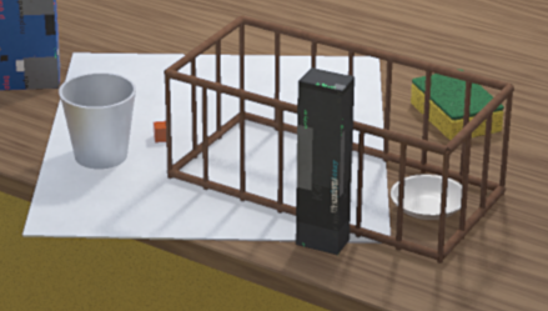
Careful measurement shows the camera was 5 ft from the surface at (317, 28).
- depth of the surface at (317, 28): 5 ft
